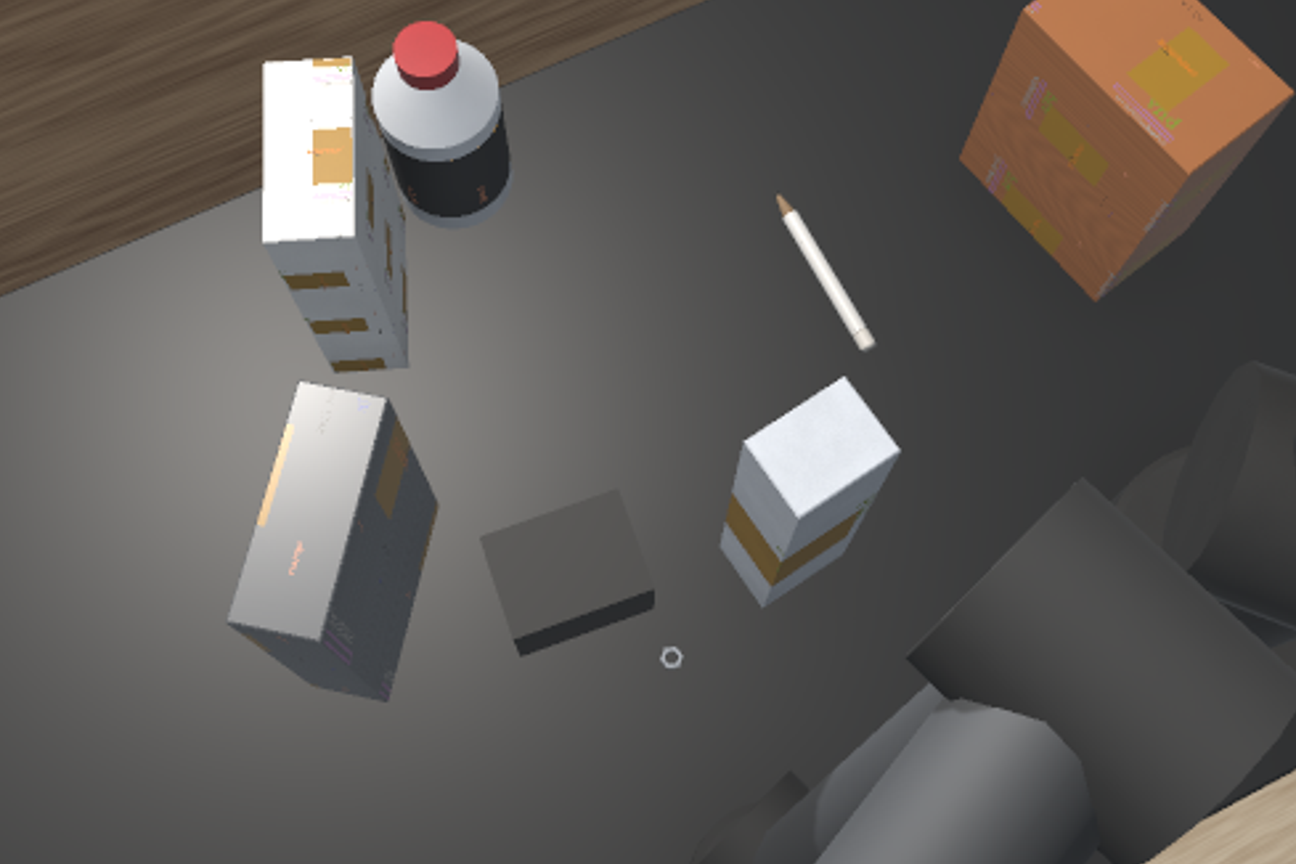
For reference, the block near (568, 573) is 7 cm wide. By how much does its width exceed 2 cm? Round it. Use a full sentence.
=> That would be 5 cm.
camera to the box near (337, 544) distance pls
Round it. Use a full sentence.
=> The depth of the box near (337, 544) is 63 cm.
